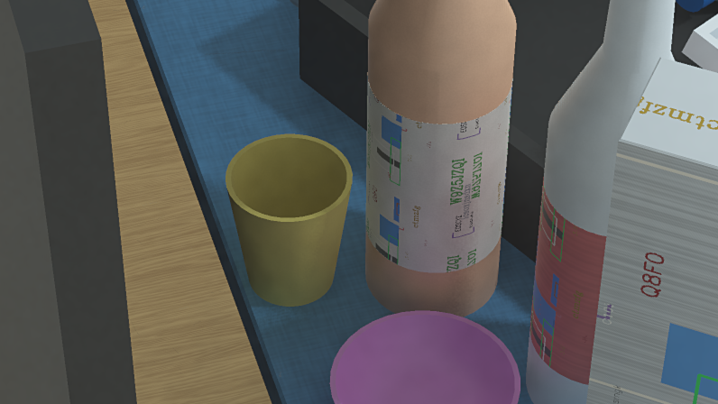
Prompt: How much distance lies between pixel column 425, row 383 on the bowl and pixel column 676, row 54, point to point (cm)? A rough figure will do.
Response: about 32 cm

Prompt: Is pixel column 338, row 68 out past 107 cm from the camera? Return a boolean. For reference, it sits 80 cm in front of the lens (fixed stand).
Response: false

